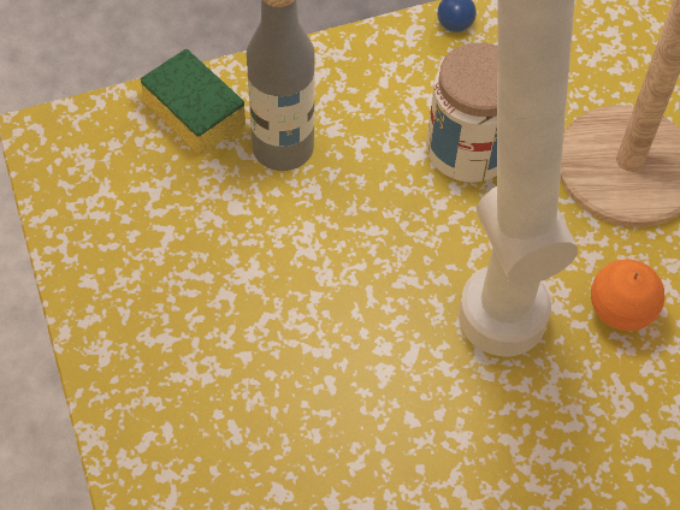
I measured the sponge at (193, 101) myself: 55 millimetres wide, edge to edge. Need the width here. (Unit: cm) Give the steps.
Actual size ≈ 5.5 cm (as stated)
Answer: 5.5 cm
